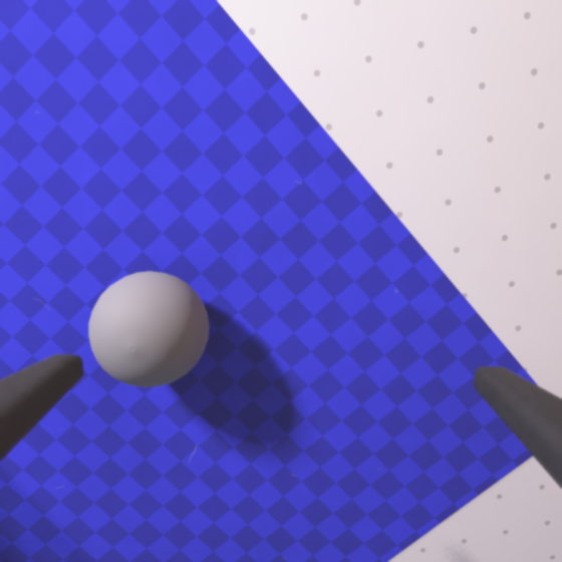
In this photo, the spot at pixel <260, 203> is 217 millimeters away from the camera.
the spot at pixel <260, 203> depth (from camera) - 217 millimeters
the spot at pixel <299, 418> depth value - 242 millimeters
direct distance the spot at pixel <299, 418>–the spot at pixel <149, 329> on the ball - 106 millimeters
